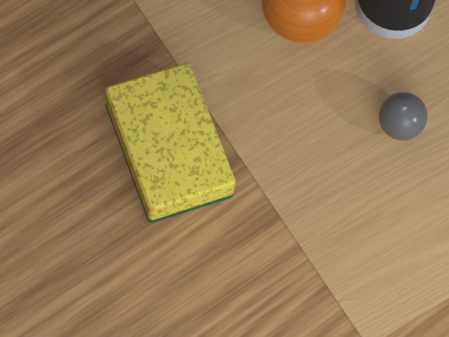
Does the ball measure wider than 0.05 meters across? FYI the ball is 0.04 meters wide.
No
